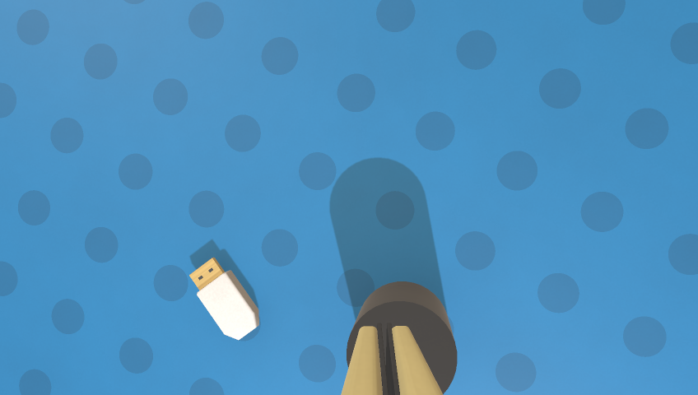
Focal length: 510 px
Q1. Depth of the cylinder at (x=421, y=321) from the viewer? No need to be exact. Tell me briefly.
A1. 19 cm from the camera.

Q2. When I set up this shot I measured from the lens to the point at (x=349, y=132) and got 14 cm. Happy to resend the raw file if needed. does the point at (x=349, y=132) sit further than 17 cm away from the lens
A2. no

